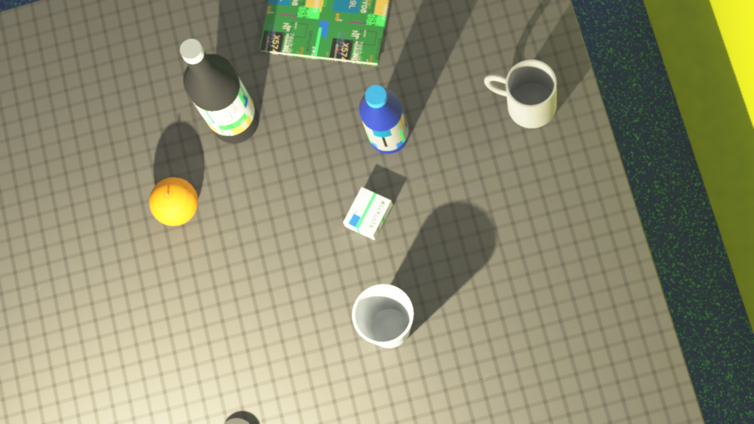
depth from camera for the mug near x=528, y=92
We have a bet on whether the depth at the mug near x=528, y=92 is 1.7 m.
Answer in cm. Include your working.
Actual size ≈ 8.4 cm
Edges: (508, 106), (552, 71)
Apparent size = √((552 − 508)² + (106 − 71)²) = 56 px
Focal length ≈ 1540 px
Depth = focal length × actual size ÷ apparent size = 1540 × 8.4 ÷ 56 = 231.0 cm
